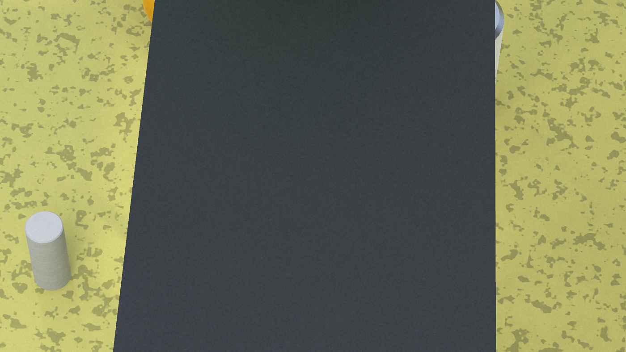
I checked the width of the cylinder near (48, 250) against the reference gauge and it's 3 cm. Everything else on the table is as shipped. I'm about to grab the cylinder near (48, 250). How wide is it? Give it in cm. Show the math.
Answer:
Physical size = 3.0 cm (given)
There's nothing to calculate: the width is 3.0 cm.
